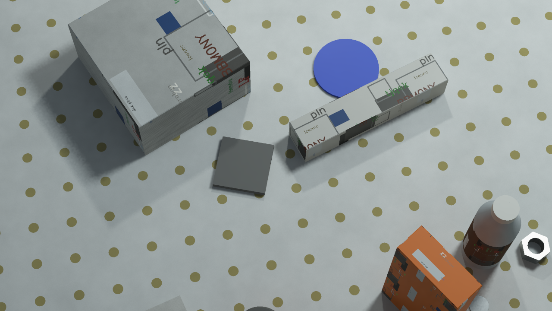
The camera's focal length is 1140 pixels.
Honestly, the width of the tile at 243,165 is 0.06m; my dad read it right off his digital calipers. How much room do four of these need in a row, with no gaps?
0.24m
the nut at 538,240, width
approx. 0.04m
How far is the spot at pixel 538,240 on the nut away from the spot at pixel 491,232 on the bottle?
approx. 0.12m
